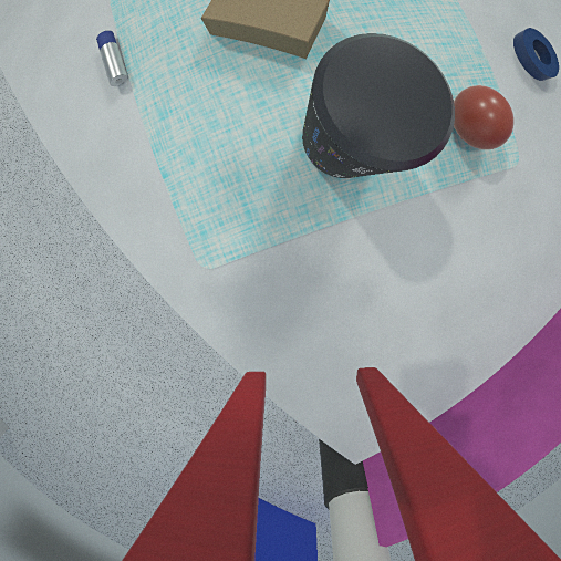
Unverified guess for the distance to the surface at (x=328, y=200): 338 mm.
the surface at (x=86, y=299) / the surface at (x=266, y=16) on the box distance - 1166 mm
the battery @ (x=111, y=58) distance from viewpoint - 168 mm
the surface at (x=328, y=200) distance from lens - 225 mm
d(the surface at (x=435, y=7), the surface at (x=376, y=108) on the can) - 234 mm
